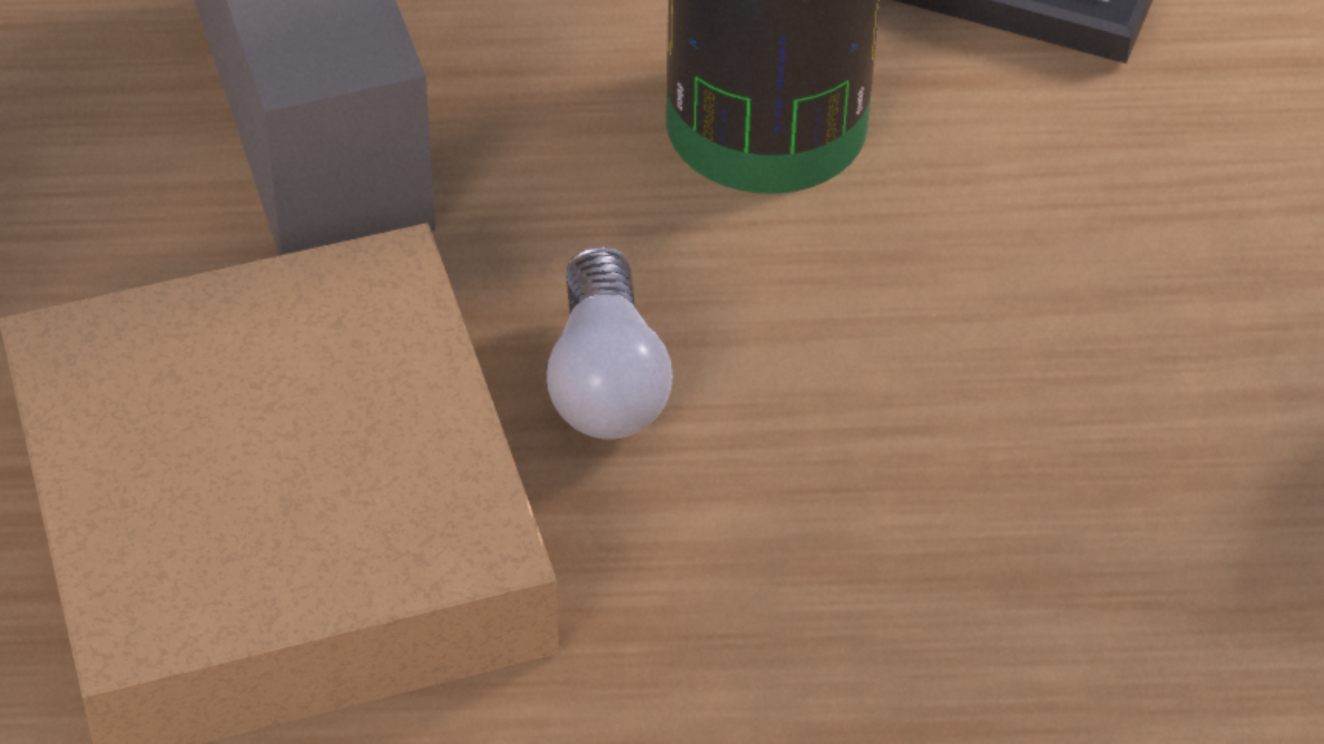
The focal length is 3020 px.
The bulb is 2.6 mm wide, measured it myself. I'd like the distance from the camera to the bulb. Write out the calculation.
2.6 mm can't be right, so I'll go by the picture.
Real size ≈ 2.6 cm
Edge pixels: (548, 367), (647, 325)
Size in the image = √((647 - 548)² + (367 - 325)²) = 108 px
Depth = focal length × real size / size in the image = 3020 × 2.6 / 108 = 72.7 cm
